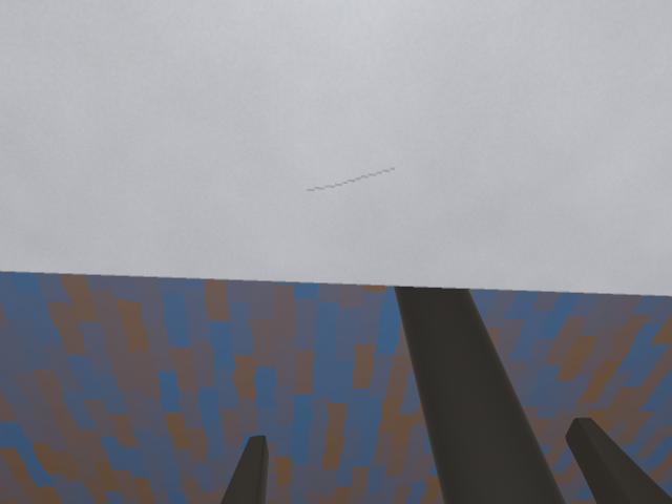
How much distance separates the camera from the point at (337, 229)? 12.2 centimetres
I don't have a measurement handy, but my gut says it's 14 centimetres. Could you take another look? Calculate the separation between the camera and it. 12.2 centimetres
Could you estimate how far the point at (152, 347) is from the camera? 121 centimetres
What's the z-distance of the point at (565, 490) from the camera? 173.4 centimetres
